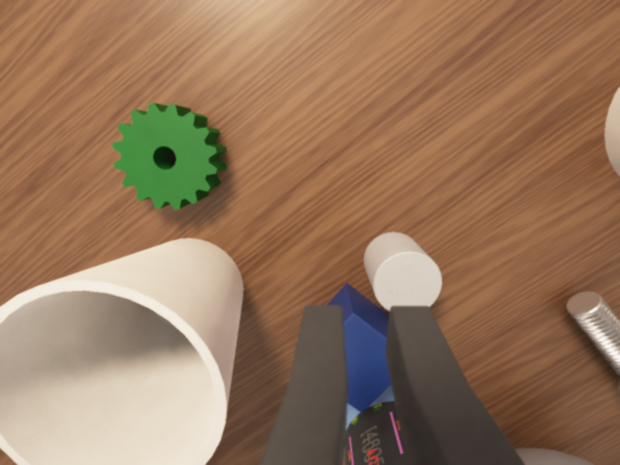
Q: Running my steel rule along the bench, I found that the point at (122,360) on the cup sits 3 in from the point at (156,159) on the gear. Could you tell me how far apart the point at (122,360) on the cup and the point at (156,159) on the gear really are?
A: 3 in.
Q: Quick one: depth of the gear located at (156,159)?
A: 5.4 in.
